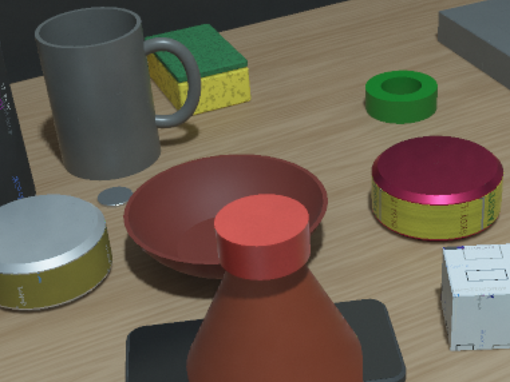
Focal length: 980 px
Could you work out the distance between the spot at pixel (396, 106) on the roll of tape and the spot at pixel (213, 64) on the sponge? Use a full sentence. The vector from the spot at pixel (396, 106) on the roll of tape to the spot at pixel (213, 64) on the sponge has a length of 151 mm.
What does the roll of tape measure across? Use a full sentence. For the roll of tape, the width is 54 mm.
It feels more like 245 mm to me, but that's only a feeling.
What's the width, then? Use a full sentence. The width across the roll of tape works out to 54 mm.
